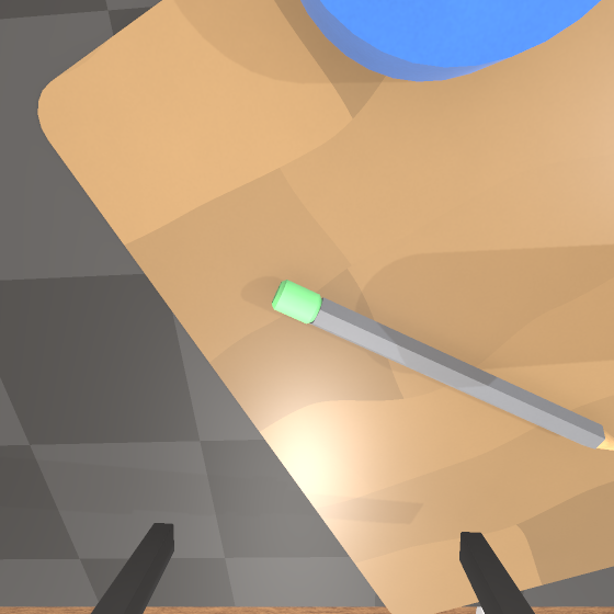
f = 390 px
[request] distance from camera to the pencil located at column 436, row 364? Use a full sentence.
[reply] The pencil located at column 436, row 364 has a depth from the camera of 10 cm.
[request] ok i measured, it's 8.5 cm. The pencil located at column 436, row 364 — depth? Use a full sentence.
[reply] Measured from the camera, the pencil located at column 436, row 364 is 8.5 cm away.
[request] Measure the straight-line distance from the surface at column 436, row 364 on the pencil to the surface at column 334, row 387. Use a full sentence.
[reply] As the crow flies, the surface at column 436, row 364 on the pencil to the surface at column 334, row 387 is 2.5 cm.
